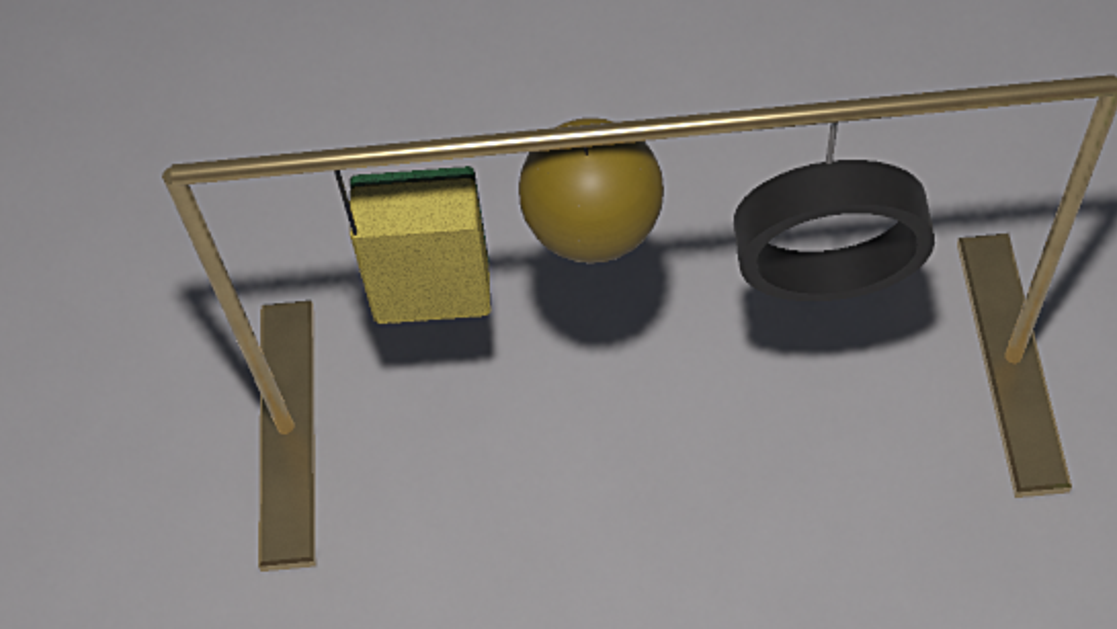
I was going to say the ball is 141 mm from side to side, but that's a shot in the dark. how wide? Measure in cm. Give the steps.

Distance: about 80.2 cm
Edge pixels: (522, 210), (663, 197)
Apparent size = sqrt((663 - 522)^2 + (210 - 197)^2) = 142 px
Focal length: about 1780 px
True size = distance * apparent size / focal length = 80.2 * 142 / 1780 = 6.4 cm
